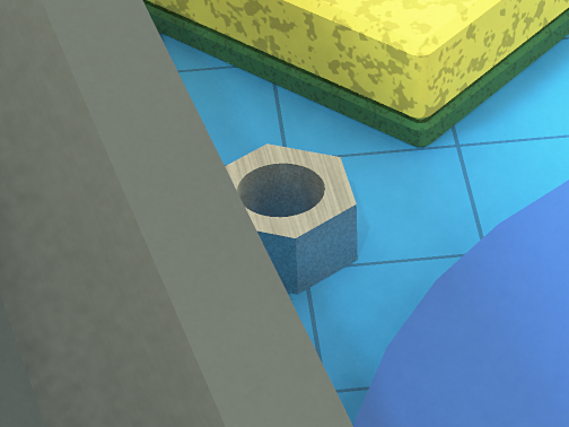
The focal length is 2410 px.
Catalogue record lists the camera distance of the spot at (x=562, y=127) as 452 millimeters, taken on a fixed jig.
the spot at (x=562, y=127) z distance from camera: 452 millimeters
